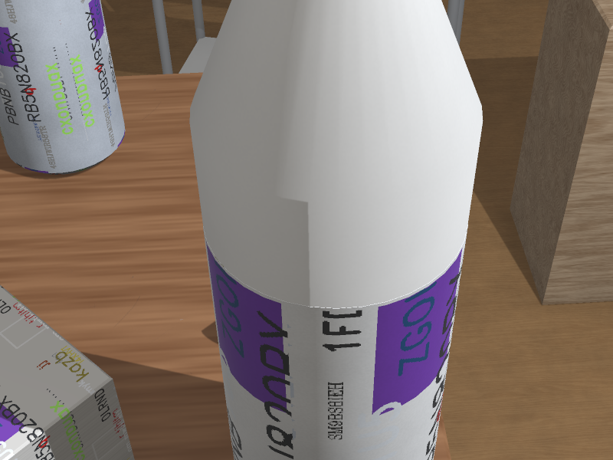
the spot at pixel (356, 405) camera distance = 25.7 centimeters
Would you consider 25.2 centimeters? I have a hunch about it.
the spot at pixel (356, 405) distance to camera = 25.7 centimeters
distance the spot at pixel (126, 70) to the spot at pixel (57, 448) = 203 centimeters
